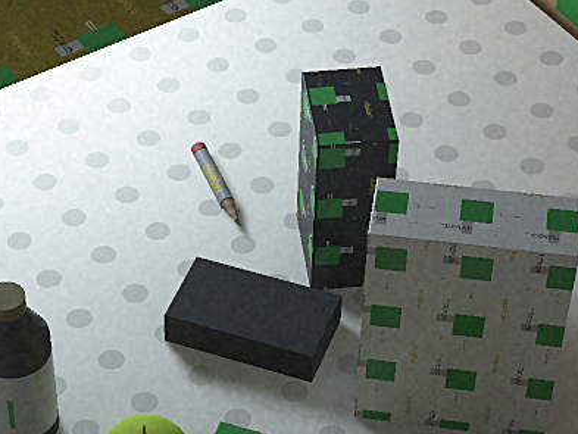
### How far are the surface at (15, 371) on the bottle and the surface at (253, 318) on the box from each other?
0.8 feet

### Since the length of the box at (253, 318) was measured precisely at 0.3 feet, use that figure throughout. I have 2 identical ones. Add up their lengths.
0.6 feet

